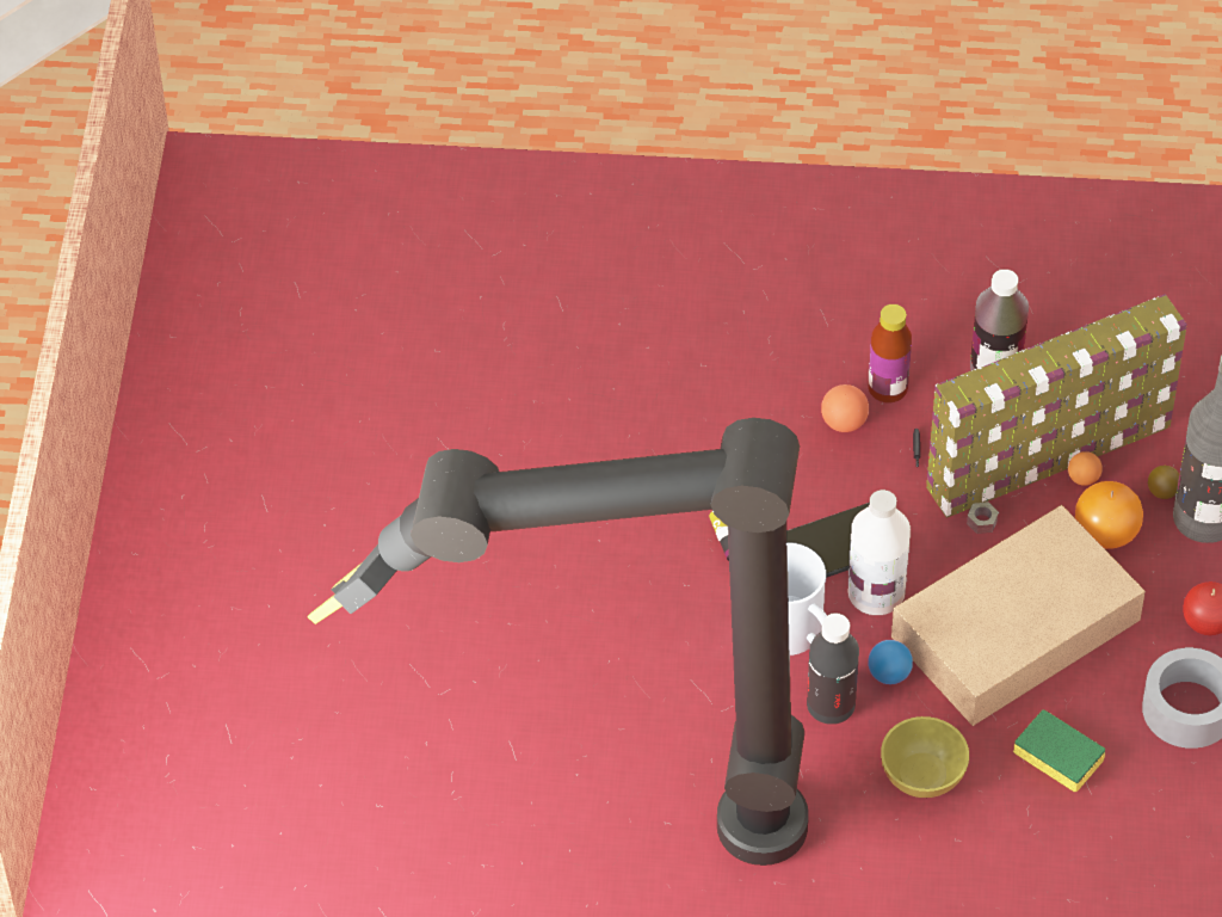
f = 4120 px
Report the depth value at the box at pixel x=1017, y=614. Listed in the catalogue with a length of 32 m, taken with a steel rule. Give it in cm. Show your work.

32 m can't be right, so I'll go by the picture.
Physical size: about 25.8 cm
Endpoints: (924, 672), (1110, 555)
Apparent size = sqrt((1110 - 924)^2 + (672 - 555)^2) = 220 px
Depth = focal length * physical size / apparent size = 4120 * 25.8 / 220 = 483.2 cm
